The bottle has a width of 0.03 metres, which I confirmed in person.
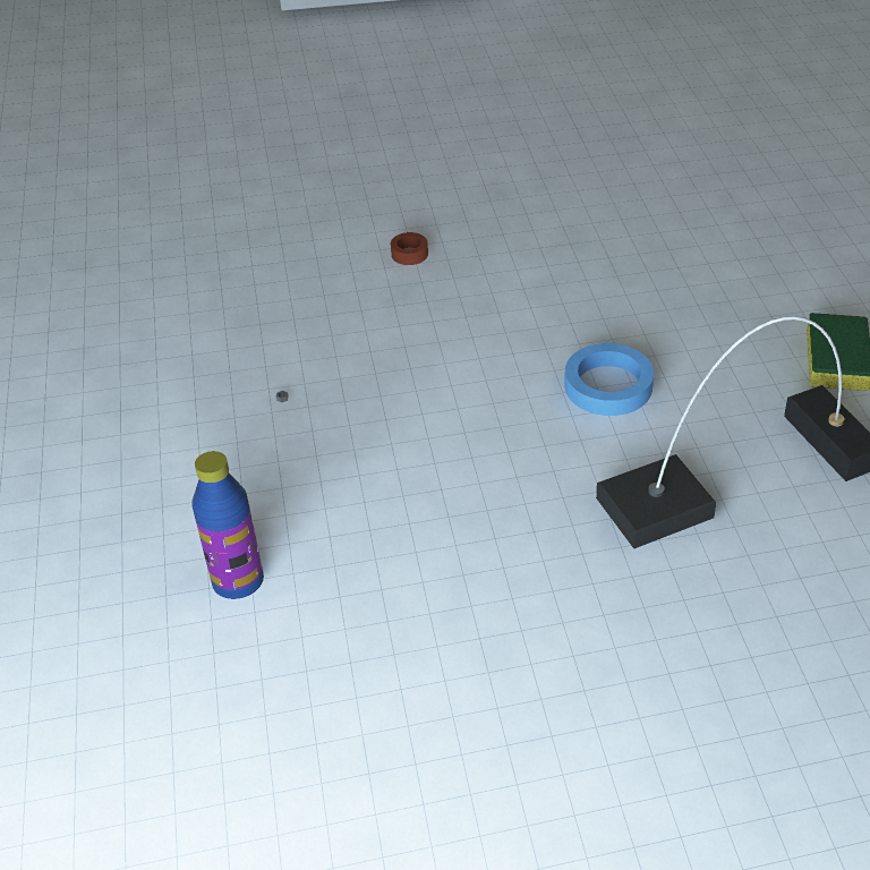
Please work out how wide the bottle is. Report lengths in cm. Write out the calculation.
Actual size ≈ 3.0 cm (your figure)
No estimate is needed, so the answer is 3.0 cm.
